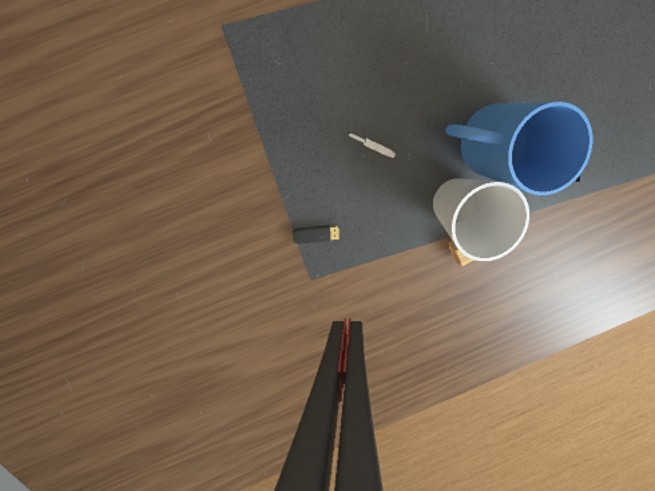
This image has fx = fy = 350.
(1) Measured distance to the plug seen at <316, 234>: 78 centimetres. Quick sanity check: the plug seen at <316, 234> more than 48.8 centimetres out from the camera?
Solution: Yes
